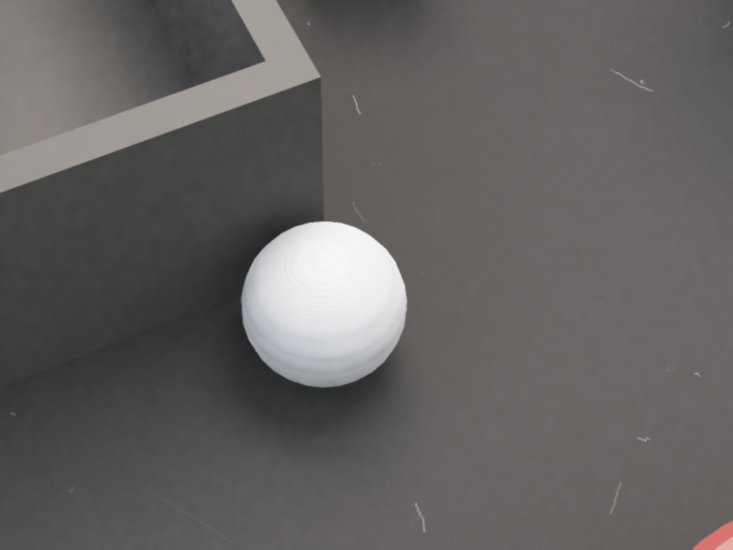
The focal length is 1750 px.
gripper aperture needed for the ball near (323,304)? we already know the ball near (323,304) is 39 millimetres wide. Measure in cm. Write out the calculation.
Real span ≈ 3.9 cm (from the question)
No estimate is needed, so the answer is 3.9 cm.
